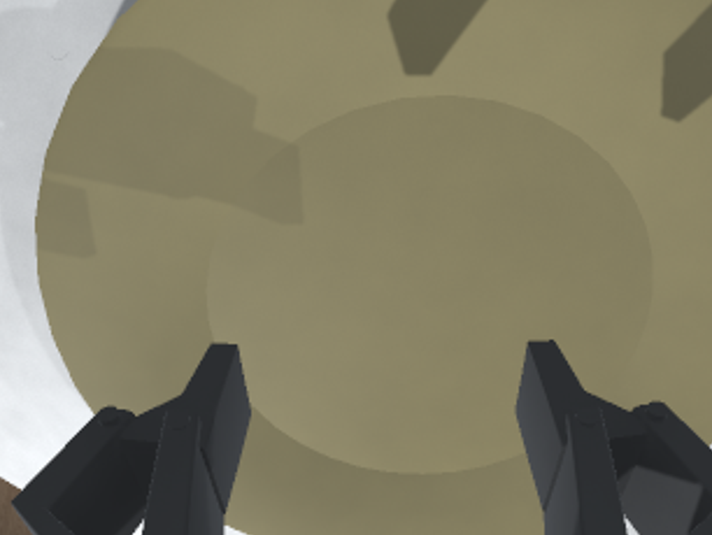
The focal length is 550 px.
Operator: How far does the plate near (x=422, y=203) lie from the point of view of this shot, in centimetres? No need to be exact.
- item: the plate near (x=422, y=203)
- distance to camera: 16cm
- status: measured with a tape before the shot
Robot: According to the information above, 16cm.
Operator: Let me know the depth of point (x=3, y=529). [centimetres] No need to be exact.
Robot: 210cm from the camera.
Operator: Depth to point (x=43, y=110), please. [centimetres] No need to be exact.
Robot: That's 15cm.
